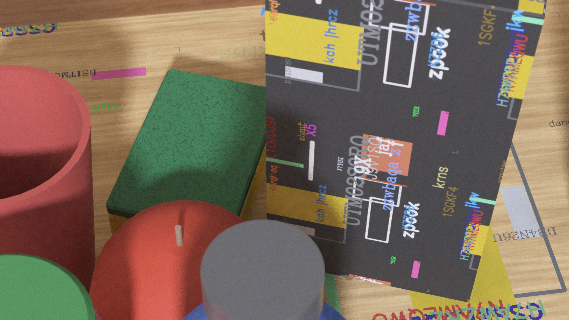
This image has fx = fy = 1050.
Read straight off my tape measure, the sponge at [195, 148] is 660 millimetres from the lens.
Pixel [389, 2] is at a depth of 470 millimetres.
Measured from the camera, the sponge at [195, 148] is 660 millimetres away.
